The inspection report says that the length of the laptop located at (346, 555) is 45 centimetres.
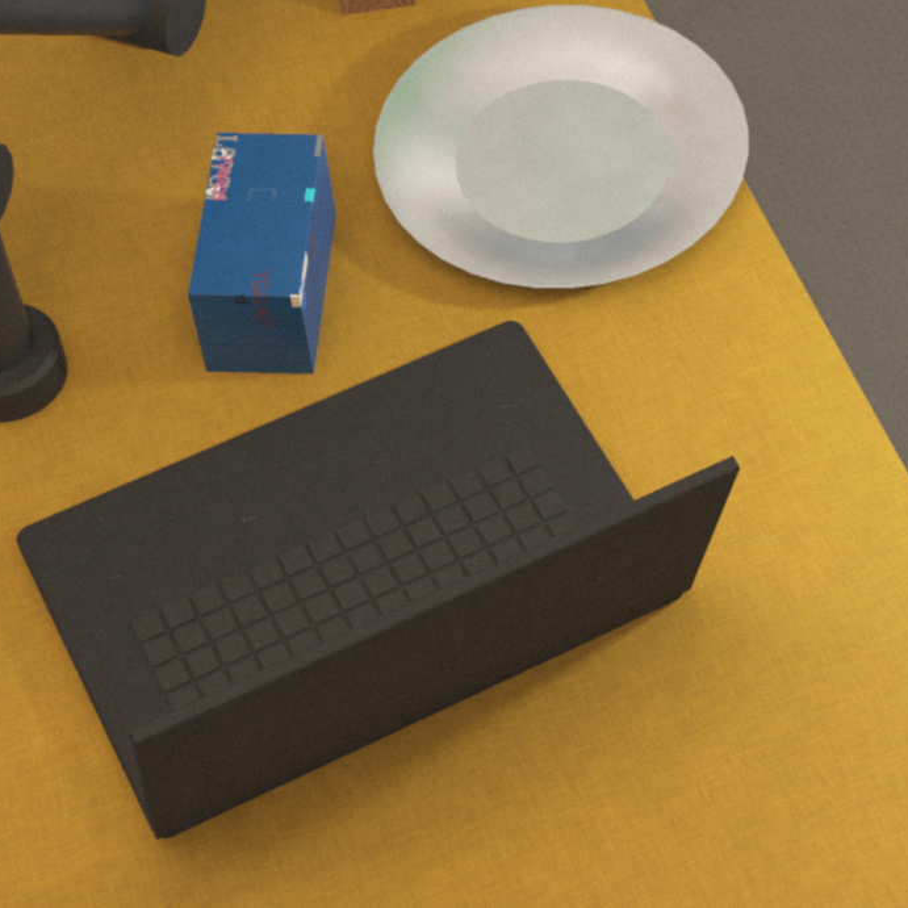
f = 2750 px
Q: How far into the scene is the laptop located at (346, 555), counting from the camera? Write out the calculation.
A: Physical size = 45.0 cm (from the question)
Opposite edges: (85, 688), (599, 446)
Size in pixels = sqrt((599 - 85)^2 + (688 - 446)^2) = 568 px
Depth = focal length * physical size / size in pixels = 2750 * 45.0 / 568 = 217.9 cm
